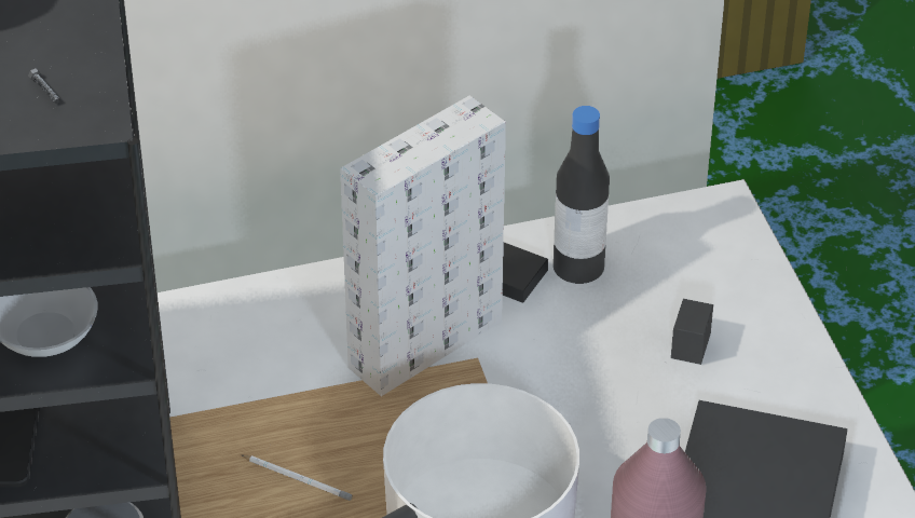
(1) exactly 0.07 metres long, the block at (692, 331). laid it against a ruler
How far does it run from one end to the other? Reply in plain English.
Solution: 0.07 metres end to end.
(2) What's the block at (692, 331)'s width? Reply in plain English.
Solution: 0.04 metres
